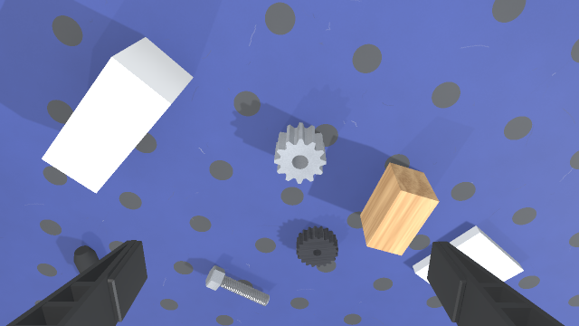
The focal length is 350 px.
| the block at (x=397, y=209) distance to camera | 22 cm. |
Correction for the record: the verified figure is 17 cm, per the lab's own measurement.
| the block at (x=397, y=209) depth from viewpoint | 17 cm. |
